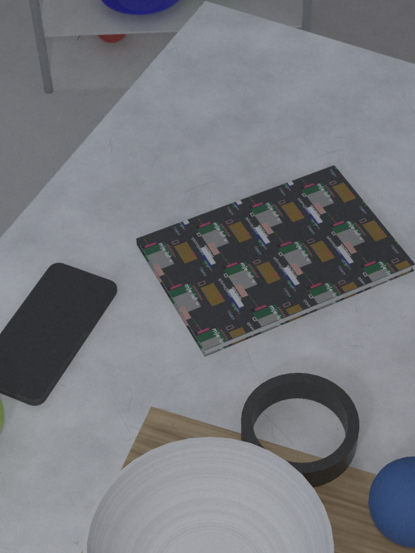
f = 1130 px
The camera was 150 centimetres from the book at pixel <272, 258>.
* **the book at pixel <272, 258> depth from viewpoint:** 150 centimetres
